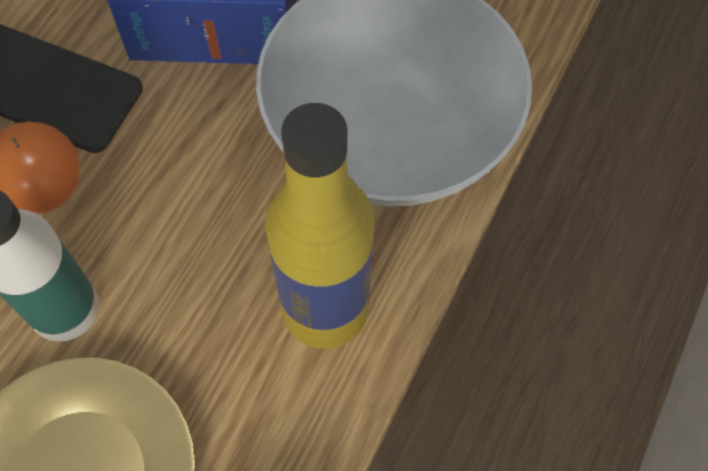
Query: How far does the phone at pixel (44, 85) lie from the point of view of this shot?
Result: Close to 0.672 metres.
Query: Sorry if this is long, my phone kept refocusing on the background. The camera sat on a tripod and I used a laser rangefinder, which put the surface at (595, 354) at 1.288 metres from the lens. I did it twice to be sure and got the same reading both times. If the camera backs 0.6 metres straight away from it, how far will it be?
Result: That comes to 1.888 metres.
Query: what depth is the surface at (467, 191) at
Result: That's 0.646 metres.
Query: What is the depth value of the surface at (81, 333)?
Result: The depth is 0.596 metres.
